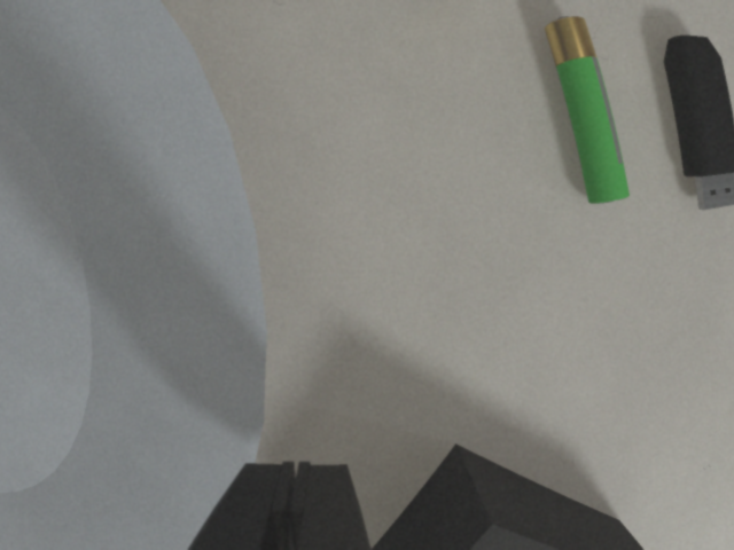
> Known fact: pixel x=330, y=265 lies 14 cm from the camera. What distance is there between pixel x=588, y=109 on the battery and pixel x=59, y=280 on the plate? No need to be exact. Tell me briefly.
I get 17 cm.
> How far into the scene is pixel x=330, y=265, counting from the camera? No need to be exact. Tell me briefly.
That's 14 cm.
